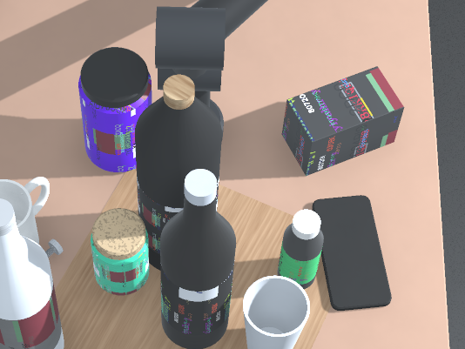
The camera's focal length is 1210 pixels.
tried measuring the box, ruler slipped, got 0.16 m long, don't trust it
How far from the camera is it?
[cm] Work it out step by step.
Physical span ≈ 14.2 cm
Edge pixels: (286, 141), (398, 98)
Apparent span = √((398 − 286)² + (141 − 98)²) = 120 px
Distance = focal length × physical span / apparent span = 1210 × 14.2 / 120 = 143.2 cm
